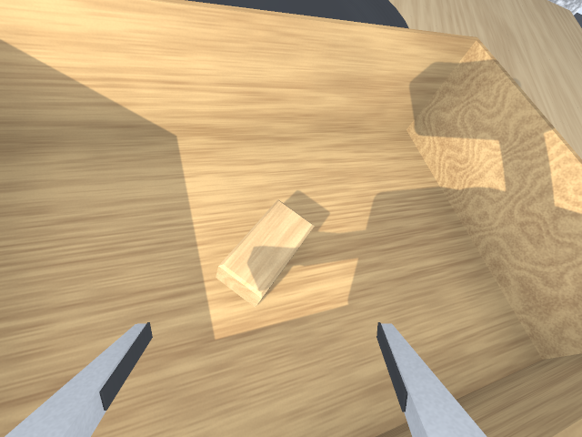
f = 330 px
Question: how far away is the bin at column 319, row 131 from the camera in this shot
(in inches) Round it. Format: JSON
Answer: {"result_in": 9}

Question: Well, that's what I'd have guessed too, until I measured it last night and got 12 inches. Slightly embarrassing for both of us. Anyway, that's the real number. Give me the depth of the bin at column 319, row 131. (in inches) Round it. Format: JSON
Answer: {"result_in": 12}

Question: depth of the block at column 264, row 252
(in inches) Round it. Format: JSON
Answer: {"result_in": 8}

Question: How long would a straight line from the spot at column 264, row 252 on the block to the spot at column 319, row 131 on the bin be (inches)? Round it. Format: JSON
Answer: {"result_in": 6}

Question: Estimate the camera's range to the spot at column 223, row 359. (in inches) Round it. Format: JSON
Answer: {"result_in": 7}

